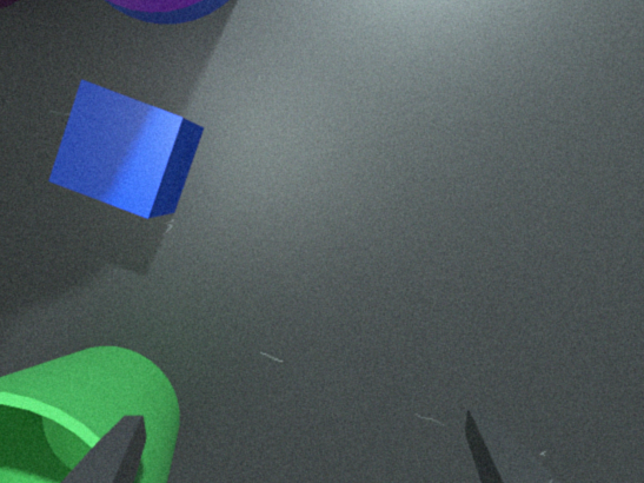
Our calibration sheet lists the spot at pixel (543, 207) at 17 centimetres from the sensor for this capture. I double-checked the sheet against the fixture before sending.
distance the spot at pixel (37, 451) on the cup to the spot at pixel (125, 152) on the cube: 9.5 centimetres
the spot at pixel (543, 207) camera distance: 17 centimetres
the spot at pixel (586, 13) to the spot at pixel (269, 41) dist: 9 centimetres
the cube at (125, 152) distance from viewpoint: 14.2 centimetres
